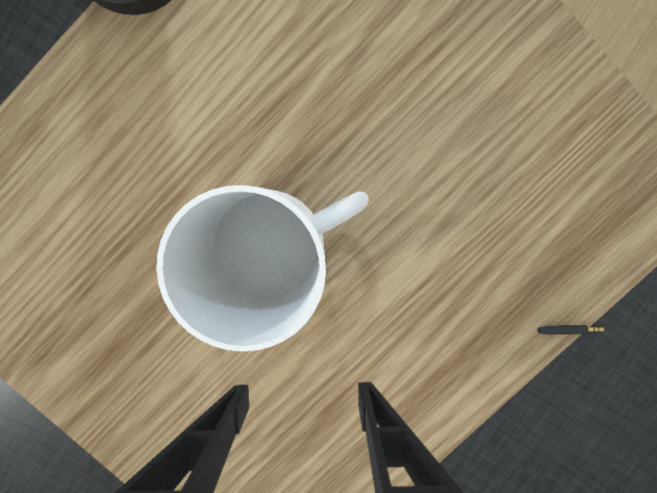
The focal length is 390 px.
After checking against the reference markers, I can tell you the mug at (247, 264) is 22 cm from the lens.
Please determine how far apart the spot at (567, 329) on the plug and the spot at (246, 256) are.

18.9 cm

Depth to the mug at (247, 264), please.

22 cm

